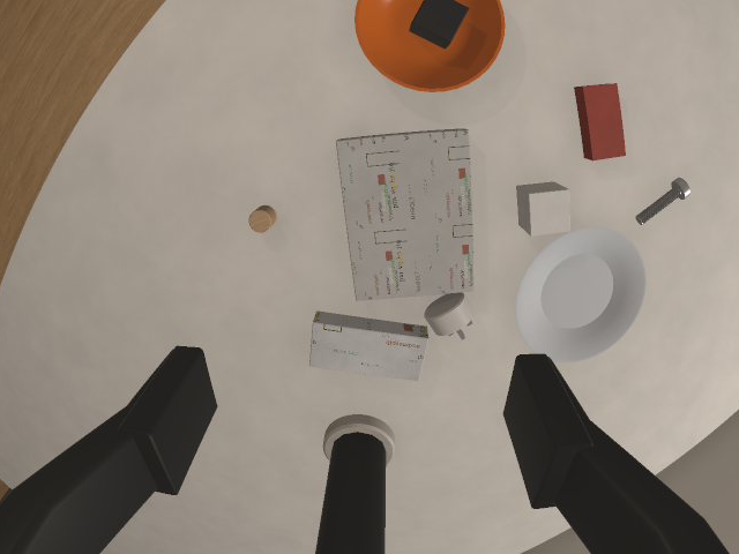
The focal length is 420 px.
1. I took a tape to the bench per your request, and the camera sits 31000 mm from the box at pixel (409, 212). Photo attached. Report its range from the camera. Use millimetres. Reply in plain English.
31000 mm can't be right. It looks like about 370 mm.
